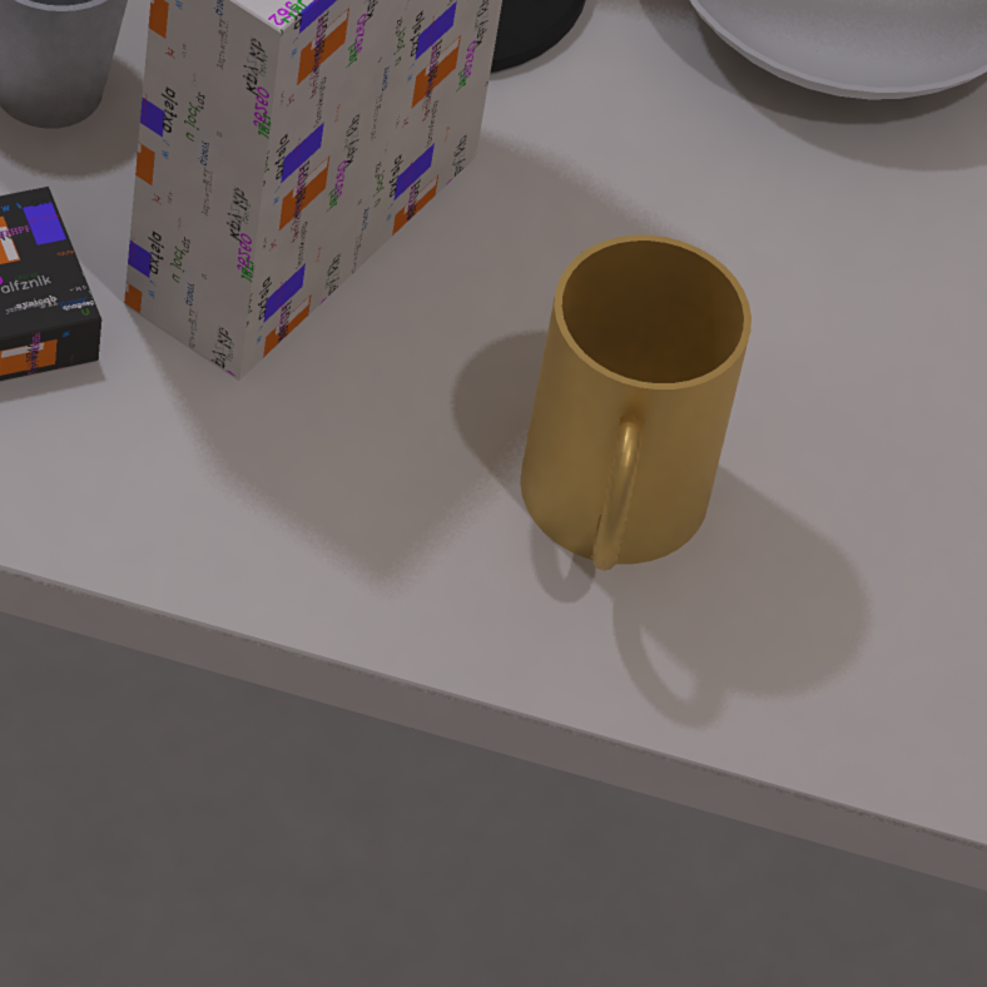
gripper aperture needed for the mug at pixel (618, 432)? 0.08 meters
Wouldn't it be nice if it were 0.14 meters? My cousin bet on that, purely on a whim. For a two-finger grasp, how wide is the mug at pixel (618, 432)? 0.08 meters
